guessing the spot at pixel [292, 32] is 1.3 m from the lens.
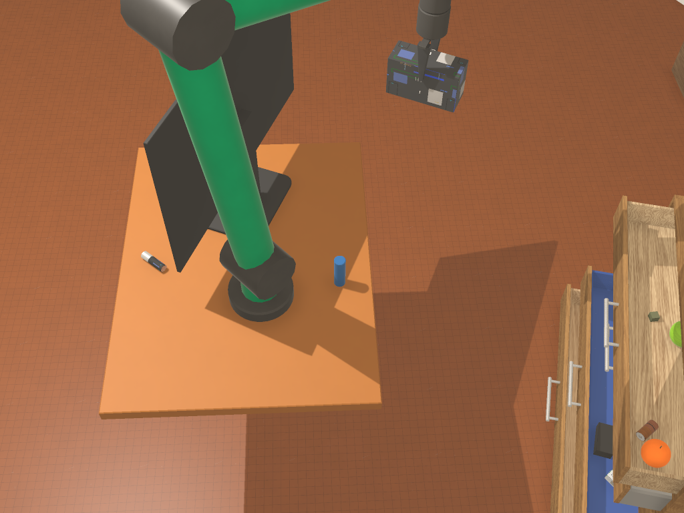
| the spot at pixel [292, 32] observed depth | 3.48 m |
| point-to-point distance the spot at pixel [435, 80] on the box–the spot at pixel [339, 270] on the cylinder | 0.45 m |
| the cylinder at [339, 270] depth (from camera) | 1.74 m |
